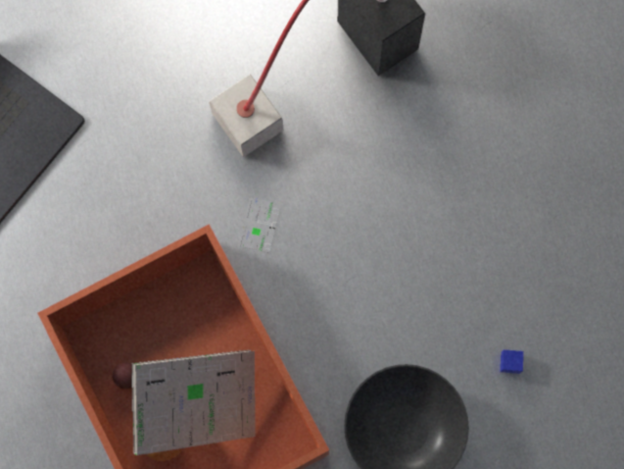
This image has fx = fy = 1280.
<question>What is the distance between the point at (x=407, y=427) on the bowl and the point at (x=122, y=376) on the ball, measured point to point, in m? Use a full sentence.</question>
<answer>The point at (x=407, y=427) on the bowl and the point at (x=122, y=376) on the ball are 0.46 m apart.</answer>
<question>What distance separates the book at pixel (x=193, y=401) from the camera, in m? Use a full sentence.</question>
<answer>The book at pixel (x=193, y=401) is at a depth of 1.98 m.</answer>
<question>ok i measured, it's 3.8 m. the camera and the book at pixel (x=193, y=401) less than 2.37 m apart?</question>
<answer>nope</answer>
